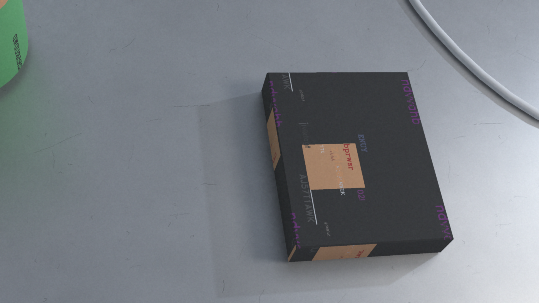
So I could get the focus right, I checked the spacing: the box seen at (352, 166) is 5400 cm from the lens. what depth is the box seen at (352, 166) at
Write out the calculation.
5400 cm can't be right, so I'll go by the picture.
True size ≈ 9.7 cm
Edges: (275, 175), (429, 150)
Size in pixels = √((429 − 275)² + (175 − 150)²) = 156 px
Focal length ≈ 730 px
Distance from the camera = focal length × true size / size in pixels = 730 × 9.7 / 156 = 45.4 cm
